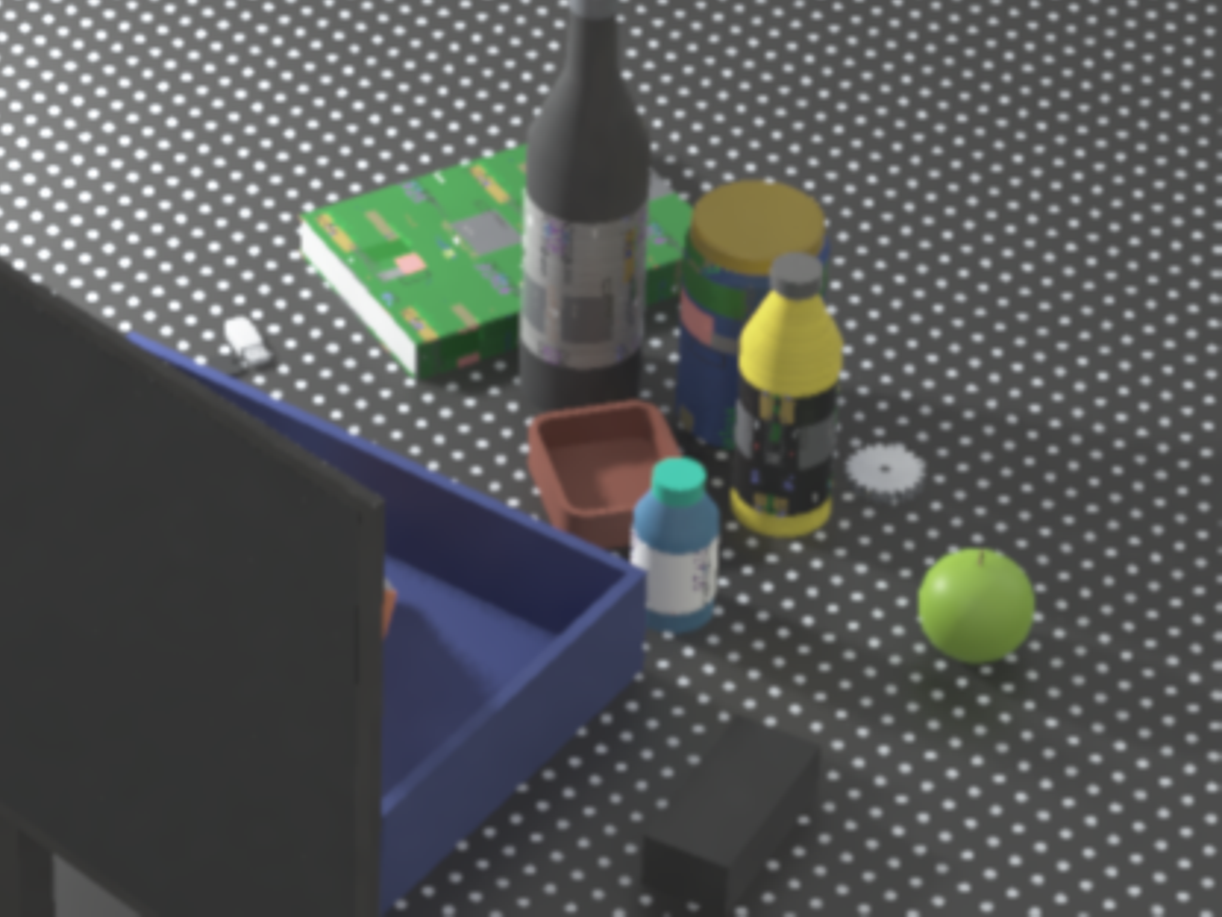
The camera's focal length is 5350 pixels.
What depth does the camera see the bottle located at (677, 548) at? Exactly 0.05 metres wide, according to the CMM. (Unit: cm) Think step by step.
Actual span = 5.0 cm (your figure)
Edge pixels: (633, 545), (715, 545)
Span in pixels = 715 - 633 = 82 px
Depth = focal length * actual span / span in pixels = 5350 * 5.0 / 82 = 326.2 cm
